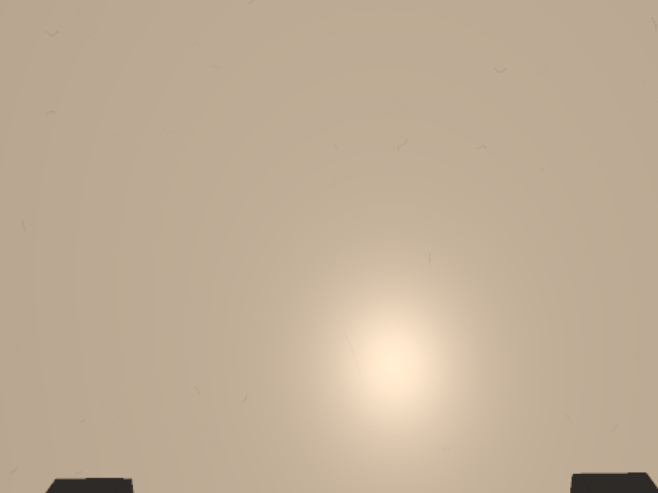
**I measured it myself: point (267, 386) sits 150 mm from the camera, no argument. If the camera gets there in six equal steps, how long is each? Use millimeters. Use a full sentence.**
That comes to 25 mm.

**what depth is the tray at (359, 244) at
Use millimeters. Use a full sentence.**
The range from the camera to the tray at (359, 244) is 137 mm.

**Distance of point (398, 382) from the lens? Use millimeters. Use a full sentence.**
The camera sees point (398, 382) at a depth of 147 mm.

